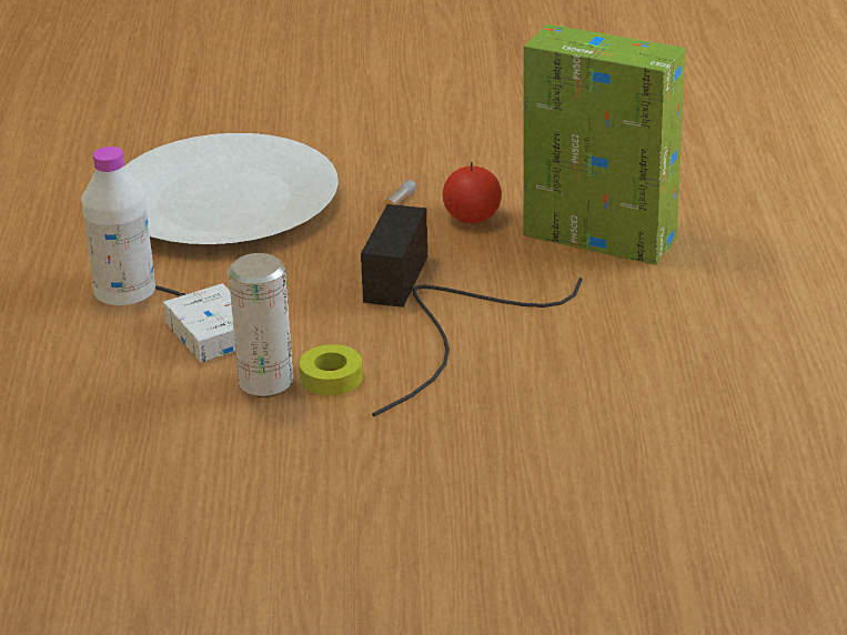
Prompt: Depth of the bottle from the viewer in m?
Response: Its depth is about 2.01 m.

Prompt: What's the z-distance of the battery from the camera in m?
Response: Close to 2.21 m.

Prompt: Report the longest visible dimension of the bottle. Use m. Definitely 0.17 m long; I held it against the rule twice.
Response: Based on your figure, 0.17 m.

